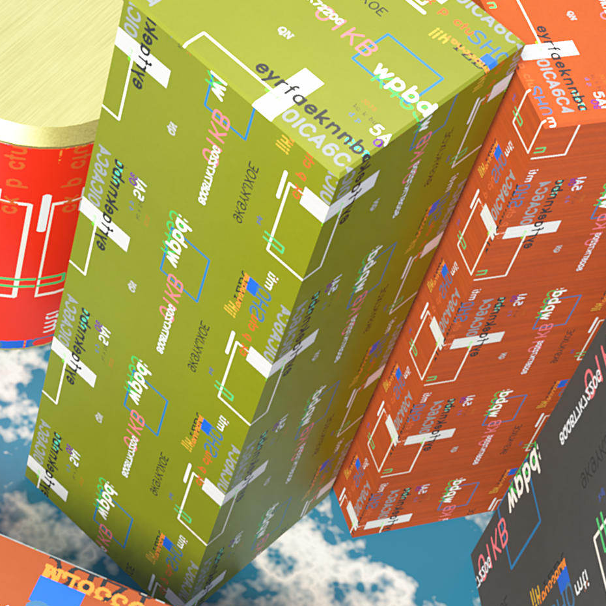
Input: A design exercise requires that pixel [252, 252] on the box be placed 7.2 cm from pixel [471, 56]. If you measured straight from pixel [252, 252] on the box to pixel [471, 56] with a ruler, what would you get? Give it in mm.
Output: 70 mm
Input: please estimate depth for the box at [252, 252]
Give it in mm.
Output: 491 mm
